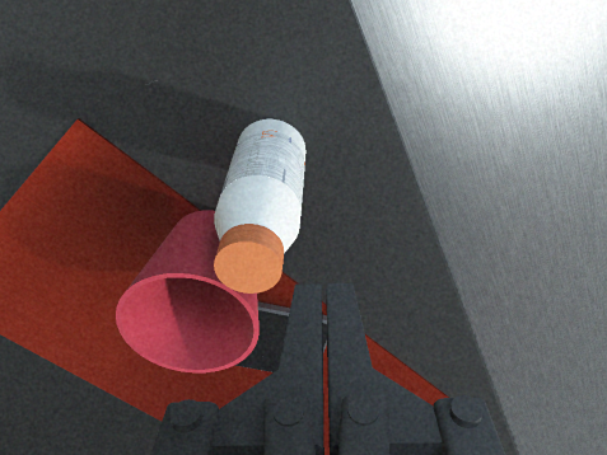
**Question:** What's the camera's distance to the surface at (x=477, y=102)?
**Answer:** 0.981 m

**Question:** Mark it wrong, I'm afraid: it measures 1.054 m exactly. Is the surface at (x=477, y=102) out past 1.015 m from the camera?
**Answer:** yes

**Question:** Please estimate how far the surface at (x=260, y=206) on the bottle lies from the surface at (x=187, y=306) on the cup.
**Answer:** 0.152 m

